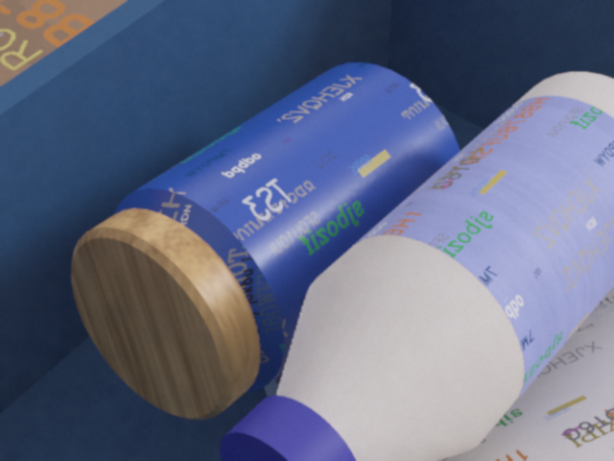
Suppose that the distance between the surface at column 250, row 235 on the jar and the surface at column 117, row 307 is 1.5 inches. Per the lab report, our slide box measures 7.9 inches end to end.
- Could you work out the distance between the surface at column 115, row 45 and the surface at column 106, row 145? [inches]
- 1.2 inches
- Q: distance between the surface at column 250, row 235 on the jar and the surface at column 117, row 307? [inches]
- 1.5 inches
